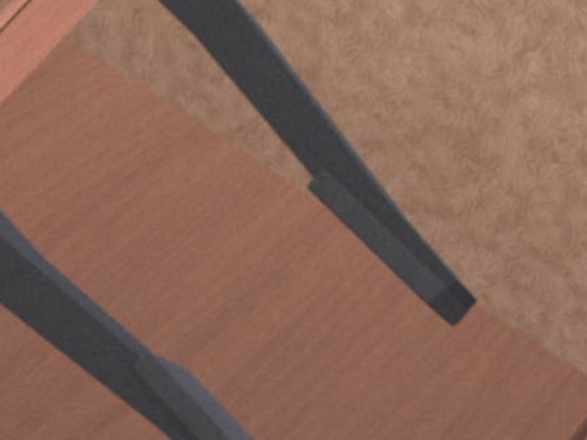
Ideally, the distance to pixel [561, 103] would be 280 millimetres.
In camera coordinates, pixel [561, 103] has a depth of 1184 millimetres.
